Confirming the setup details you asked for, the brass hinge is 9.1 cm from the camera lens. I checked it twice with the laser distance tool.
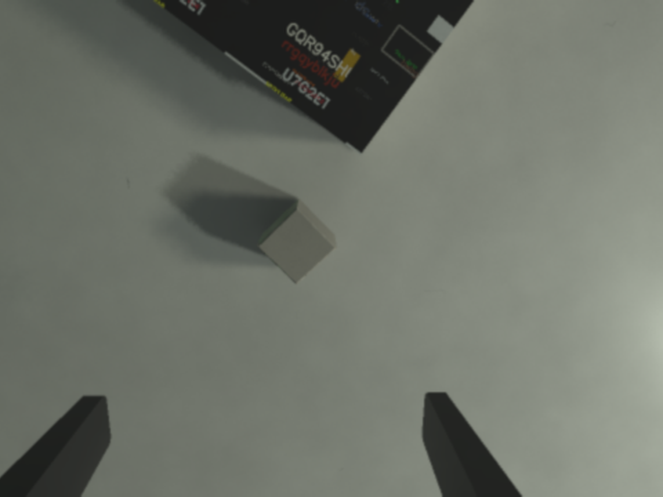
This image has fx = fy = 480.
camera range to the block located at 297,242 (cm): 19.8
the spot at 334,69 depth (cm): 17.6
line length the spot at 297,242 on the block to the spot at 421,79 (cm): 8.7
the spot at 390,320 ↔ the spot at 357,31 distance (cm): 13
